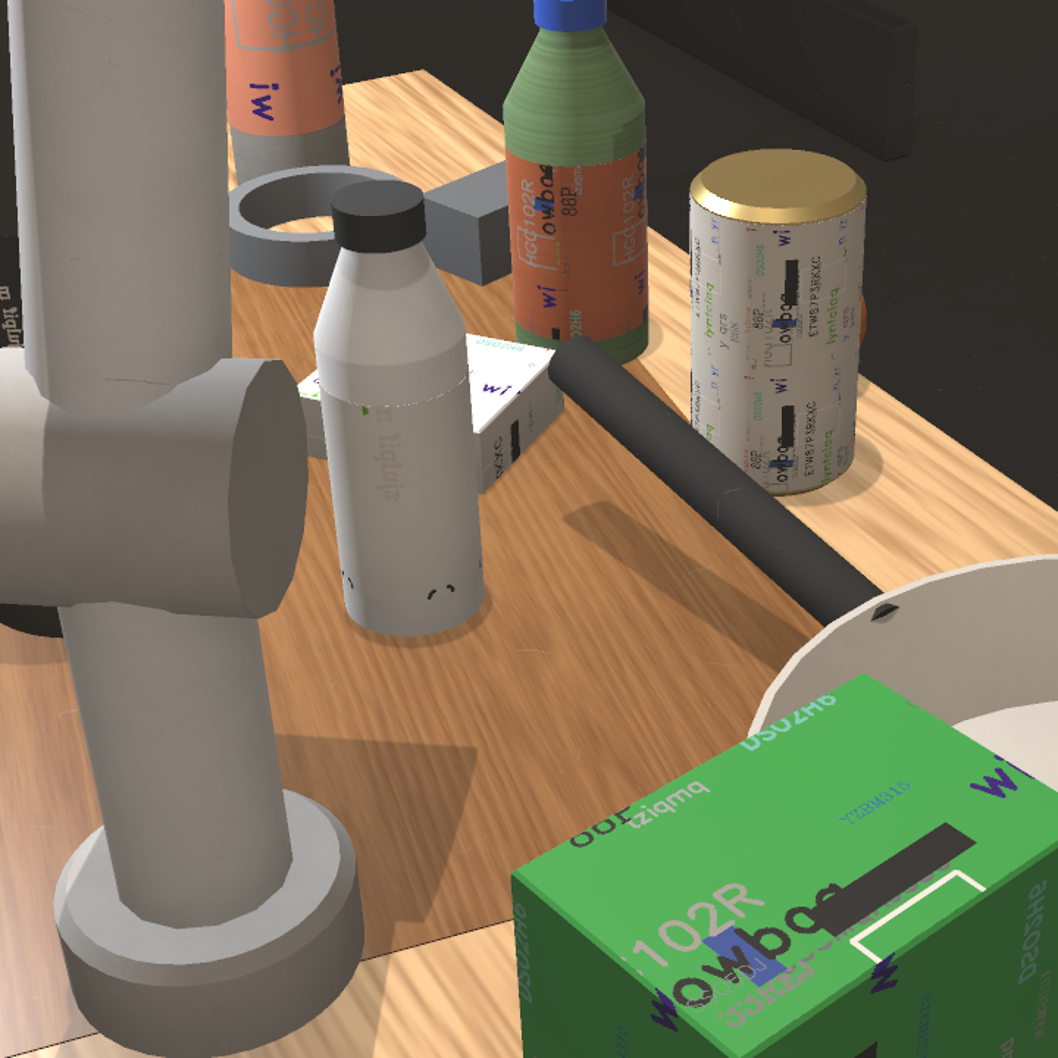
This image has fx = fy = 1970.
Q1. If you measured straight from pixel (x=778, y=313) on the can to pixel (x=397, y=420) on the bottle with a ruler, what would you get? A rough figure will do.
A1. Close to 16 centimetres.

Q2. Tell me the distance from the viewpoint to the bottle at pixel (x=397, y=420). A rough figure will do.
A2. It's 65 centimetres away.

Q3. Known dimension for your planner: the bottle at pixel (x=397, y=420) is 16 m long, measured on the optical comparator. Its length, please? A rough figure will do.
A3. That 16 m doesn't fit this picture. I'd estimate 16 centimetres.

